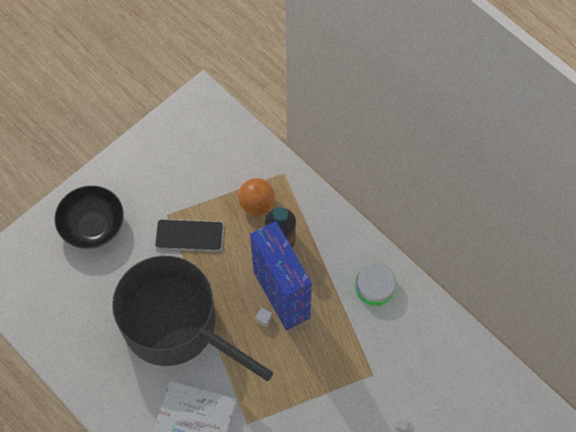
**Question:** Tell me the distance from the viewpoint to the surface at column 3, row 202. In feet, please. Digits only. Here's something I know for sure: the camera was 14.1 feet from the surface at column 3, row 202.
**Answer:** 14.1

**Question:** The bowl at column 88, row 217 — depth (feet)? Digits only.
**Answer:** 10.5

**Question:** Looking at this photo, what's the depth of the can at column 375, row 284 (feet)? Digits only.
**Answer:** 10

